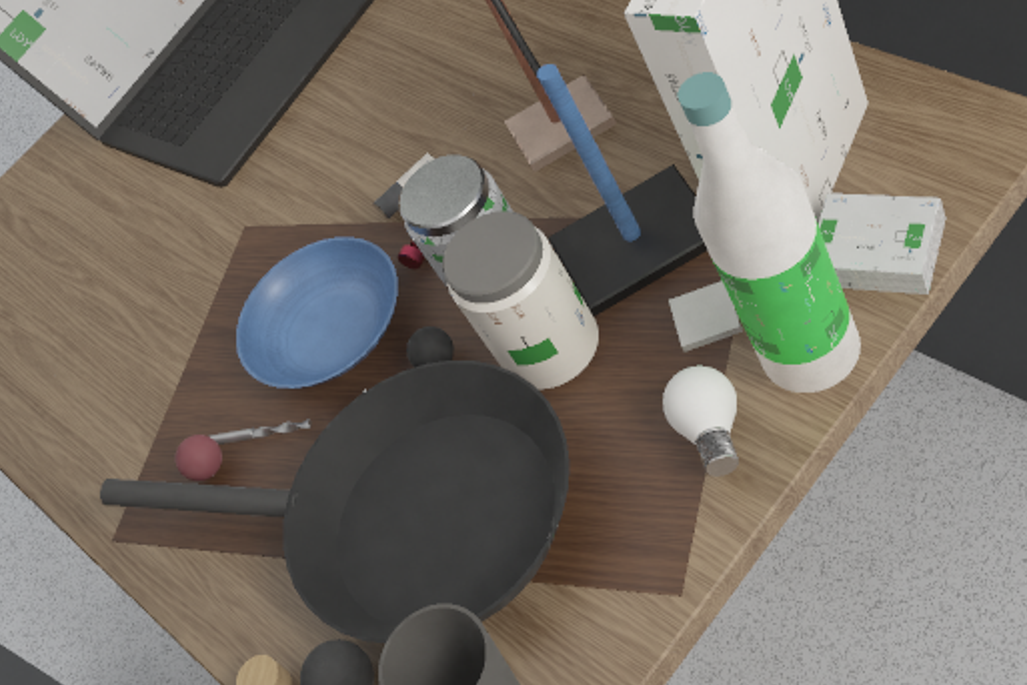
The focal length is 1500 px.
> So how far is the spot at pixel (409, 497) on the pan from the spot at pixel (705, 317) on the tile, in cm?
Roughly 27.7 cm
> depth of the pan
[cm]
Roughly 119.9 cm
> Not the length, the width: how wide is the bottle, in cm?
Roughly 7.2 cm
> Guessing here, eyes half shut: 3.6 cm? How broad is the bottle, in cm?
Roughly 7.2 cm
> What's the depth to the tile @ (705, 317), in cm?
Roughly 118.8 cm
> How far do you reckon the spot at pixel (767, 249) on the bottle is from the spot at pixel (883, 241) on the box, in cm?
Roughly 19.3 cm
